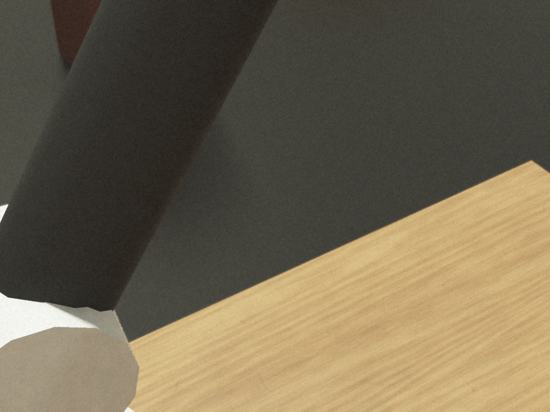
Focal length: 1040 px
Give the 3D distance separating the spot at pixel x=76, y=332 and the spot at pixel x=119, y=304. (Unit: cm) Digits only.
148
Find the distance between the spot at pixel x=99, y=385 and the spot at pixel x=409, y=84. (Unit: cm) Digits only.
202.9
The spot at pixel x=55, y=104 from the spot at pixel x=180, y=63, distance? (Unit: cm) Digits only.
4.9
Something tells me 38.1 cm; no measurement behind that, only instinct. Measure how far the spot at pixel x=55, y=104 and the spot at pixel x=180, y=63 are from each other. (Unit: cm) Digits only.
4.9
